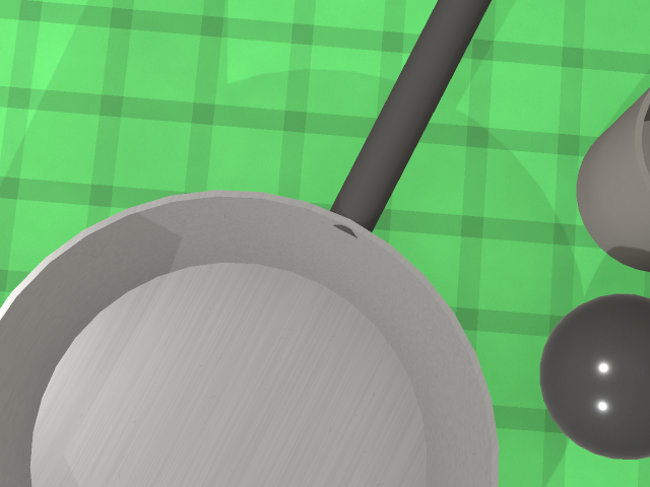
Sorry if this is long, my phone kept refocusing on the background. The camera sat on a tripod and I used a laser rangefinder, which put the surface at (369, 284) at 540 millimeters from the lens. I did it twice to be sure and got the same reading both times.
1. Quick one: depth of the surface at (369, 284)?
540 millimeters
